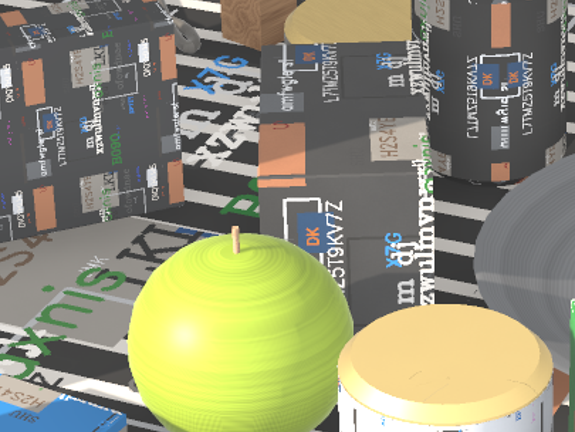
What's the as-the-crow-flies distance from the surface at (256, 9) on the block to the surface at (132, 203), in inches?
6.9 inches.
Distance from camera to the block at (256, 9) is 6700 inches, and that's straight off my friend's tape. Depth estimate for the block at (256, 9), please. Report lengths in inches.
Roughly 49.9 inches. The 6700 inches figure must have the wrong number or unit.
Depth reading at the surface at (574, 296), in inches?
41.2 inches.
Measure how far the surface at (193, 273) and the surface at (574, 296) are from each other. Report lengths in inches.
7.2 inches.
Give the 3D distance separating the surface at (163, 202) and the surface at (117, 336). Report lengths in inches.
4.1 inches.
